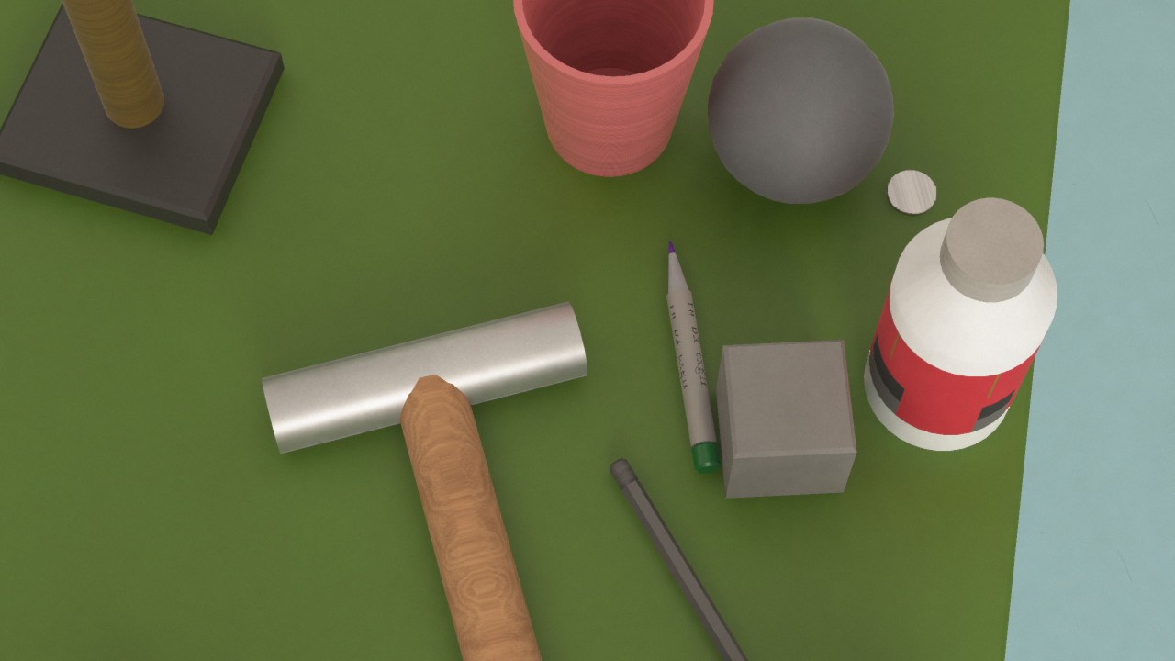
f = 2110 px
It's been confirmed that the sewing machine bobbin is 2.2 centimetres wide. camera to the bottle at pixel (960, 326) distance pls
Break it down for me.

True span ≈ 5.1 cm
Endpoints: (890, 287), (1033, 358)
Span in pixels = √((1033 − 890)² + (358 − 287)²) = 160 px
Distance = focal length × true span / span in pixels = 2110 × 5.1 / 160 = 67.3 cm
